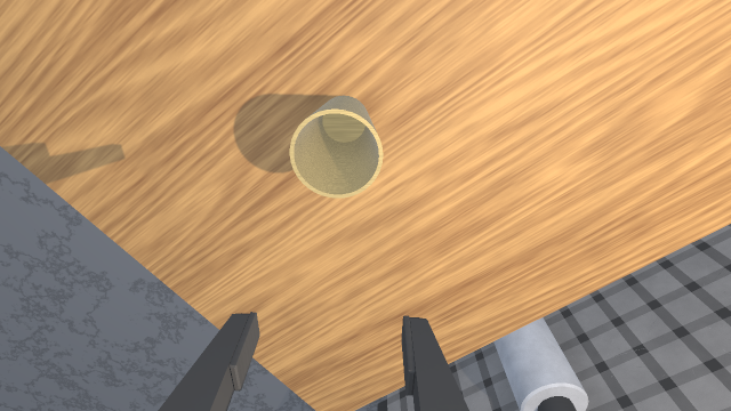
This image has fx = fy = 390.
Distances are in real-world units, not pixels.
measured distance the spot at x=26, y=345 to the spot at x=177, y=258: 1698 mm.
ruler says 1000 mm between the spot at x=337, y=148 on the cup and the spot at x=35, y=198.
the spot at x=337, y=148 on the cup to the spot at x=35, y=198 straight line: 1000 mm.
